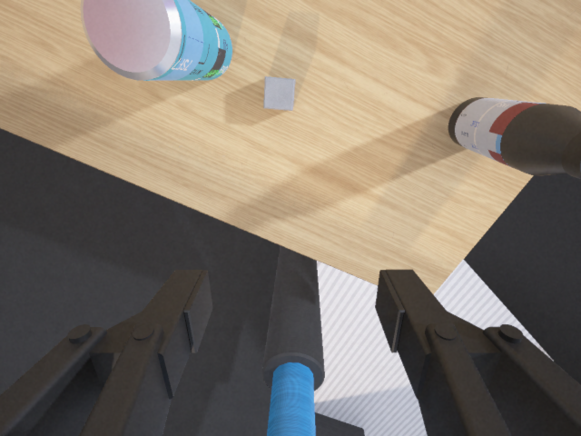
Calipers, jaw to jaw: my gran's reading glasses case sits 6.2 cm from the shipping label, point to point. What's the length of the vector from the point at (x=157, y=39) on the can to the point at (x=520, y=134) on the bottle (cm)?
22.9 cm
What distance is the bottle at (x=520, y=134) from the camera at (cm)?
19.9 cm
